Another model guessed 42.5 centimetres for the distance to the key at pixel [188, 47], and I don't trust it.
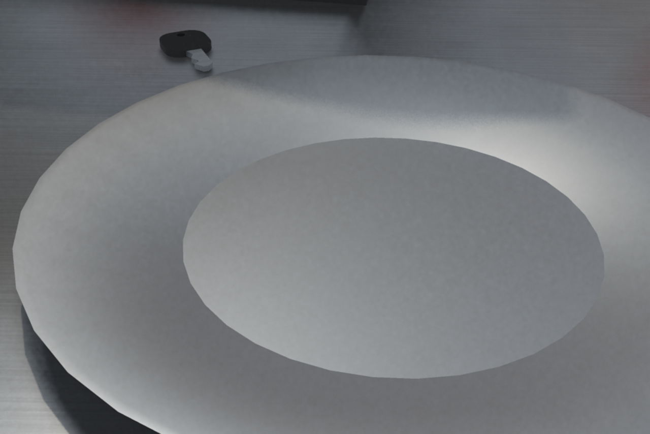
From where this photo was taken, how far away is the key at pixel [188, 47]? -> Approximately 47.5 centimetres
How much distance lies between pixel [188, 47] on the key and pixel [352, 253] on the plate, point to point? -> Approximately 18.4 centimetres
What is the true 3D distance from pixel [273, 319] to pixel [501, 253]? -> Approximately 8.3 centimetres
